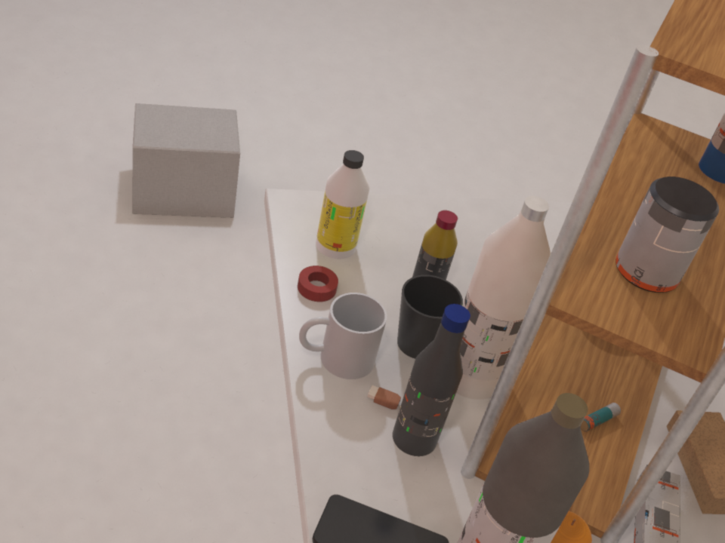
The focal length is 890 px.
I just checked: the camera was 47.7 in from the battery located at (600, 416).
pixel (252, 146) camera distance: 113.3 in
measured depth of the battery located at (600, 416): 47.7 in
